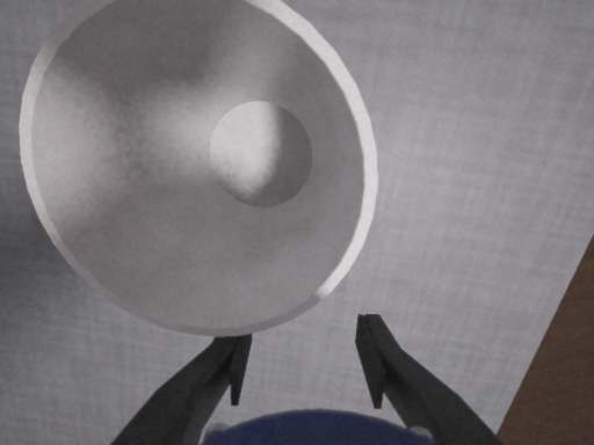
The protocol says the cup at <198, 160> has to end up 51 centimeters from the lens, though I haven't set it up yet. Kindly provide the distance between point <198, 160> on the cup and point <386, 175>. Approximately 10.3 centimeters.
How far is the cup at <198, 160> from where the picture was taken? About 15.1 centimeters.
